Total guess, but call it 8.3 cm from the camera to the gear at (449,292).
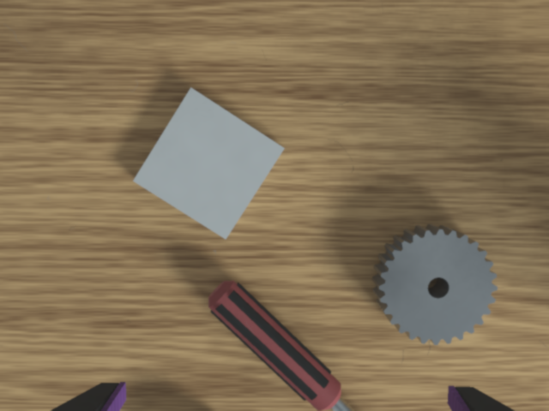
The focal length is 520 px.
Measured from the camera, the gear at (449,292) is 22.4 cm away.
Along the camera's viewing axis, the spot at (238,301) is 22.5 cm out.
